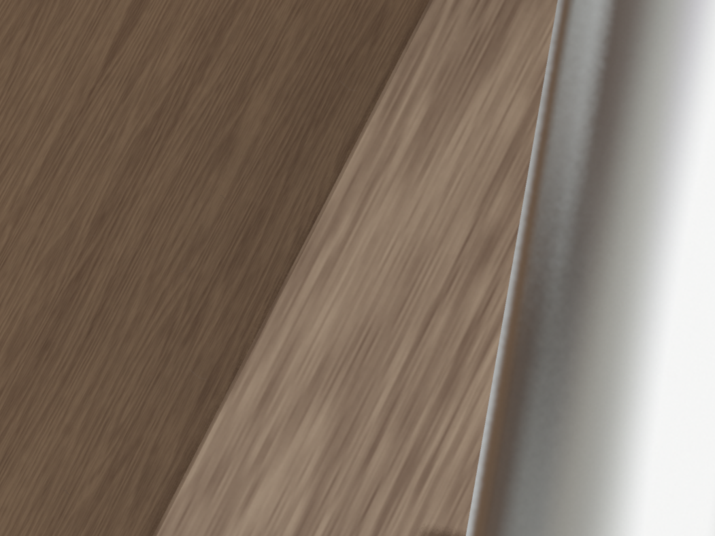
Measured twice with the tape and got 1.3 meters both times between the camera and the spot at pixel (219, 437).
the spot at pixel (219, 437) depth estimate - 1.3 meters
